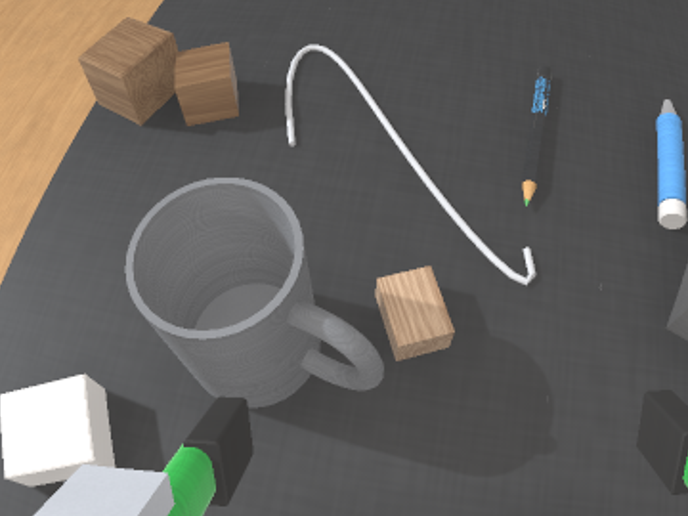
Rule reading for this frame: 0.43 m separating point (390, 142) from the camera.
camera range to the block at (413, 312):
0.333 m
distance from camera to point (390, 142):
0.43 m
